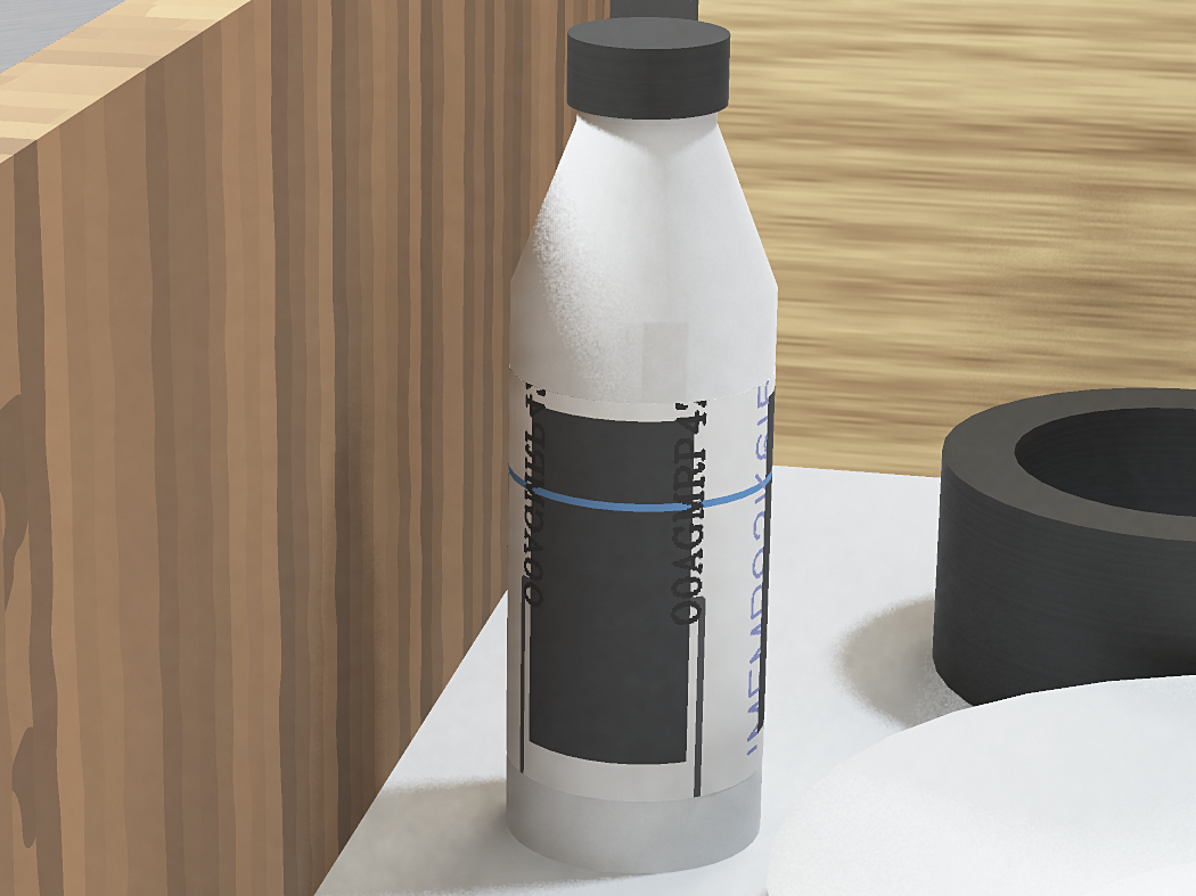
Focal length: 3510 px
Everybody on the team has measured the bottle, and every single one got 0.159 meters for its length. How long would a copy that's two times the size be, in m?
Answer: 0.318 meters
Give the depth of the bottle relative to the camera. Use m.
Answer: Approximately 0.633 meters
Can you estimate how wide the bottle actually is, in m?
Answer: Approximately 0.049 meters
